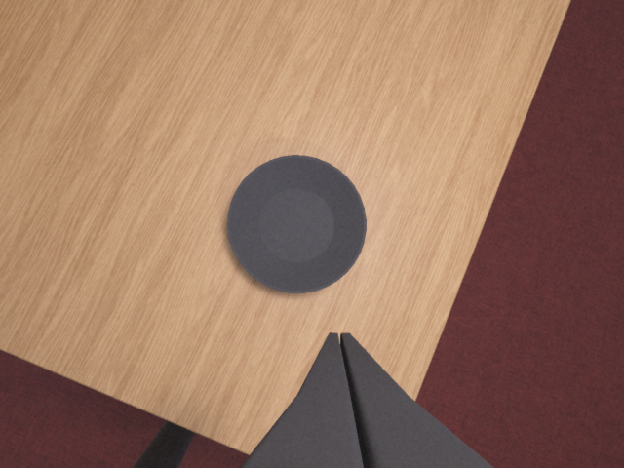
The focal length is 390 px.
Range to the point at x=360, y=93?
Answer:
It's about 475mm away.
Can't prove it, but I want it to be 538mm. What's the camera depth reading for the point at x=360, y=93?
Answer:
About 475mm from the camera.
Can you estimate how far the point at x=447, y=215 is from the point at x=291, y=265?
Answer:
About 198mm, straight-line.
